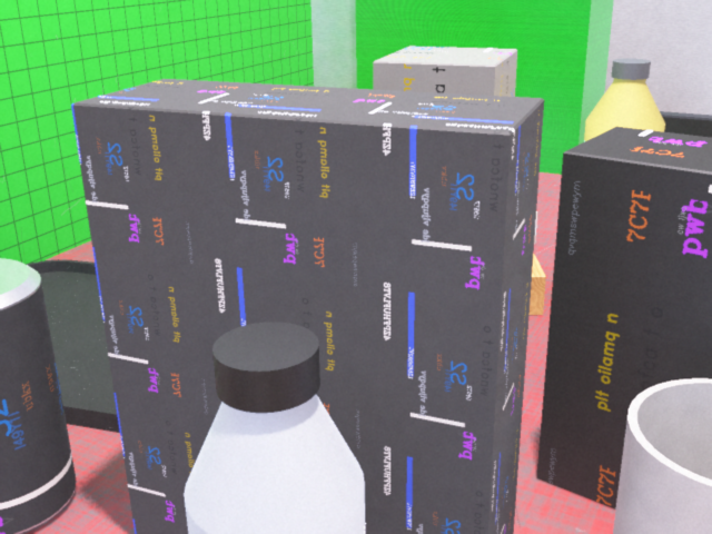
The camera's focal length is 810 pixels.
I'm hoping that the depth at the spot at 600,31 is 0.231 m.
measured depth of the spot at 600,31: 2.446 m.
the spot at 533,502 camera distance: 0.404 m.
